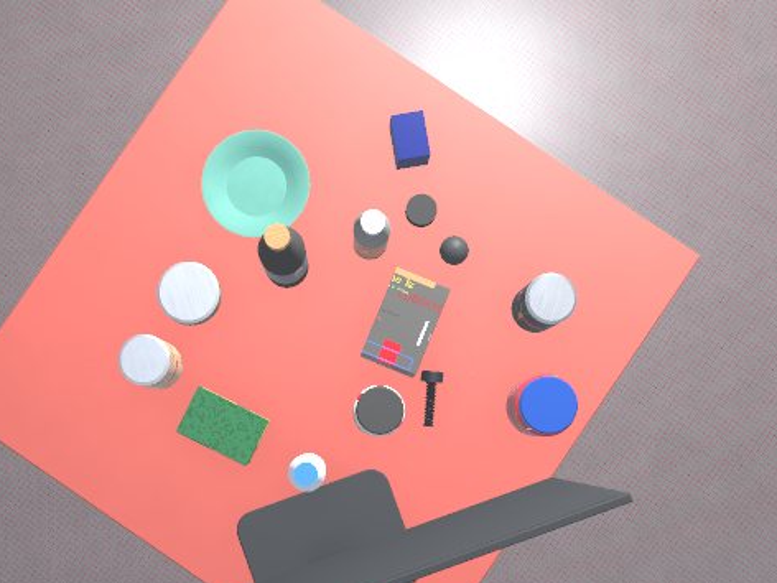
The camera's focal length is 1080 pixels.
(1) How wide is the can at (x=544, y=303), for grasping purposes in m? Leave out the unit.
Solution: 0.06
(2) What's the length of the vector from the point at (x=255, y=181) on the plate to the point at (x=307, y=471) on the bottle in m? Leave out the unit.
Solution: 0.42
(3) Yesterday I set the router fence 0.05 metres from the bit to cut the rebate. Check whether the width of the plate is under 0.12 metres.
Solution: no
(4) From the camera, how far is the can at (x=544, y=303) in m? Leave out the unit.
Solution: 1.38
